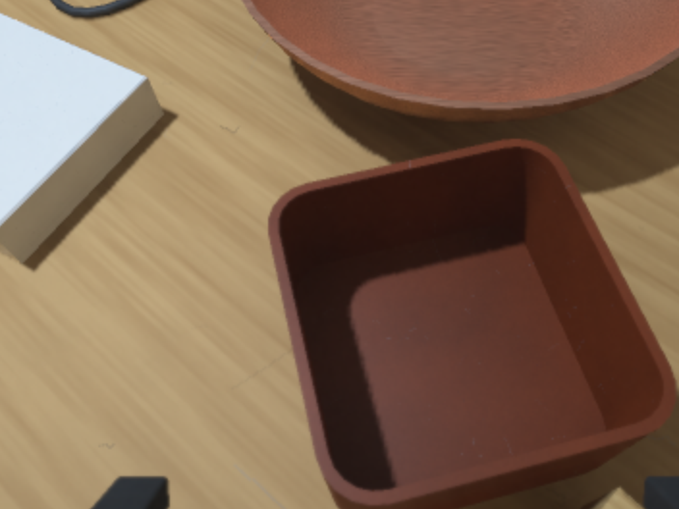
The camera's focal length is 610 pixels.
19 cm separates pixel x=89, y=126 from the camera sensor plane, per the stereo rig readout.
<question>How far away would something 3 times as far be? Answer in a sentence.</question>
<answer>It works out to 57 cm.</answer>
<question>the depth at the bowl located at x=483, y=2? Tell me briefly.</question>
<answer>23.1 cm.</answer>
